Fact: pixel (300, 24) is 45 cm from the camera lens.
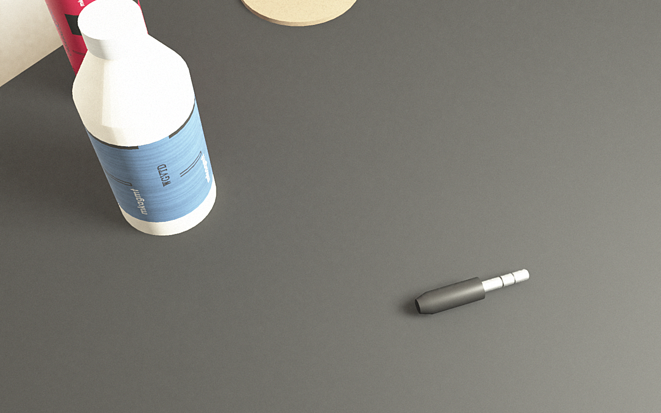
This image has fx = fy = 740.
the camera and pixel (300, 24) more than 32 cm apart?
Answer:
yes
